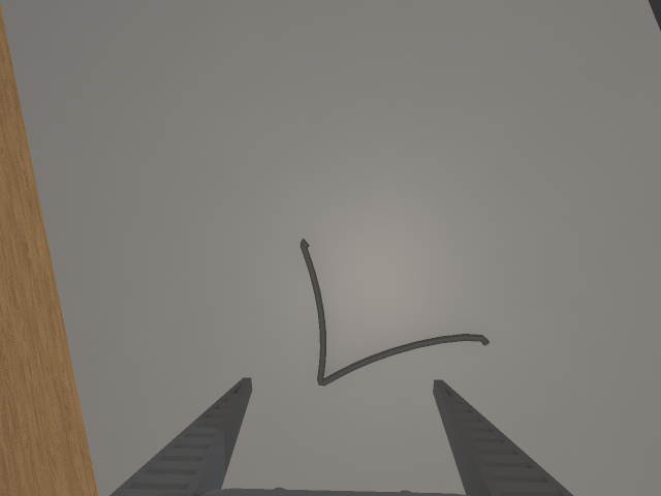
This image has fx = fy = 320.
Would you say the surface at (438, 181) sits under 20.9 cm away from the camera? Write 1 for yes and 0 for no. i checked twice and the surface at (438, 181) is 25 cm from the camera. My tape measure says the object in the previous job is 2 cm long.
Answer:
0.
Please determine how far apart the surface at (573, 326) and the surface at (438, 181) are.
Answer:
14.5 cm.
